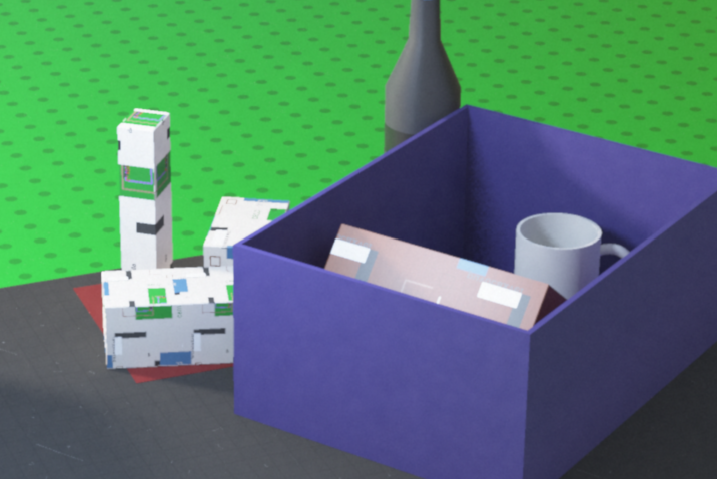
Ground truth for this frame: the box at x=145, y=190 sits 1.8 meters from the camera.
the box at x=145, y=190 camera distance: 1.8 meters
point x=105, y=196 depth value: 3.25 meters
